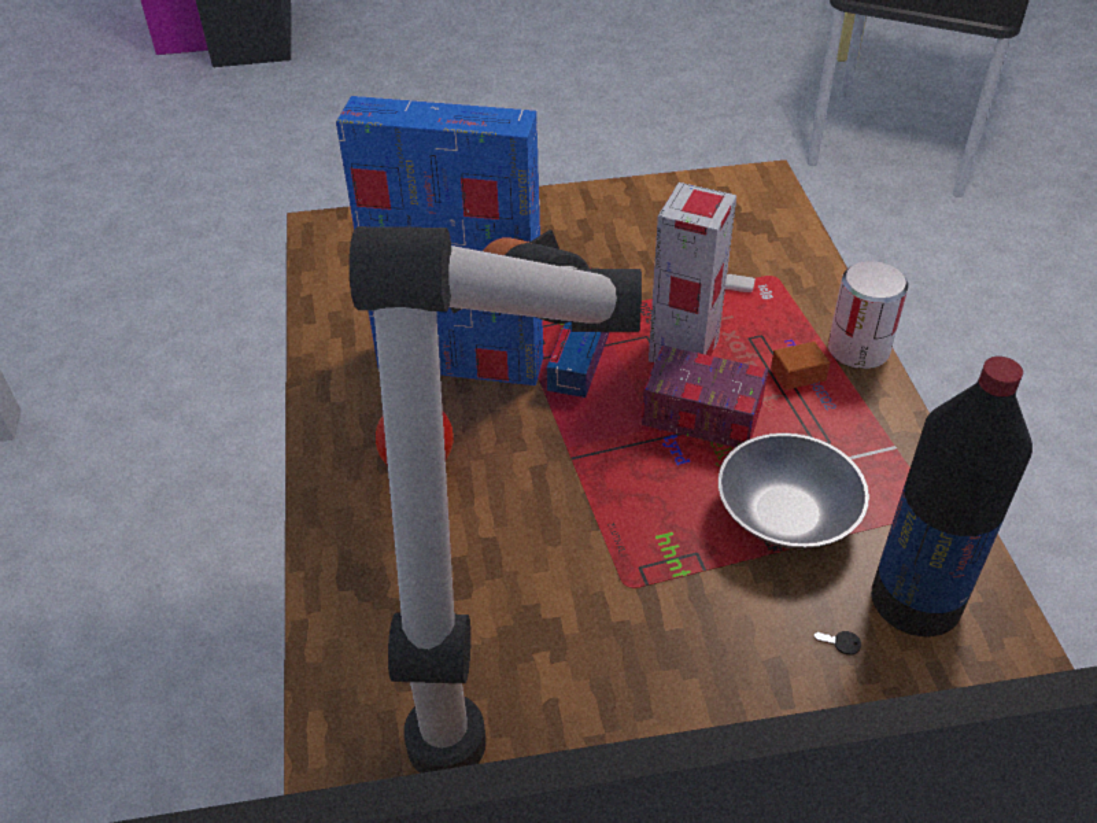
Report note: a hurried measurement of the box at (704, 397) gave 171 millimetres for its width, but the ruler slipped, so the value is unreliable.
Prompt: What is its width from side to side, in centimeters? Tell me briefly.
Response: Probably around 12.7 cm.

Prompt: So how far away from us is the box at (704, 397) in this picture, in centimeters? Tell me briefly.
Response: It's roughly 121.6 cm from the lens.

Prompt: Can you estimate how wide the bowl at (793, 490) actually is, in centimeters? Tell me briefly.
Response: Roughly 15 cm.

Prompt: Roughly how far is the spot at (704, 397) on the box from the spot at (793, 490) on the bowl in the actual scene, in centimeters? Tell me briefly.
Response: Roughly 13.8 cm in a straight line.

